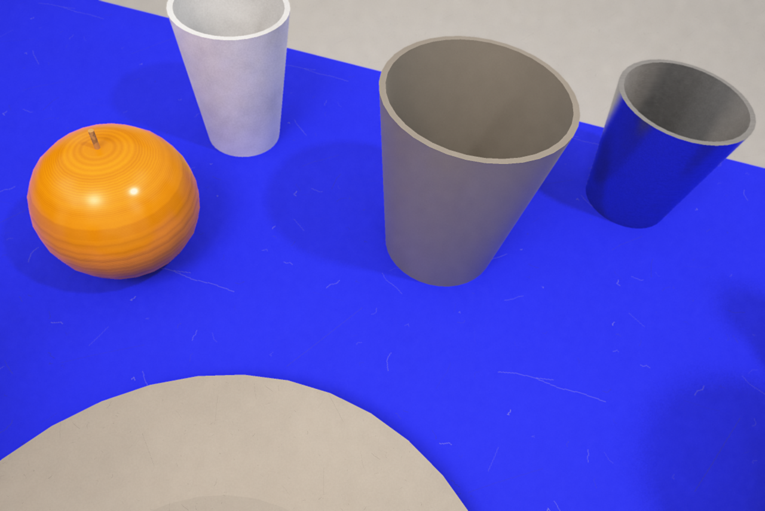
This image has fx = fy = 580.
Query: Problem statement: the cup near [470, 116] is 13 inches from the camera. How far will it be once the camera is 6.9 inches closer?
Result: 6.1 inches
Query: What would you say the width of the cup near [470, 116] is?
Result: 3.4 inches
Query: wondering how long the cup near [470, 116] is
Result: 5 inches
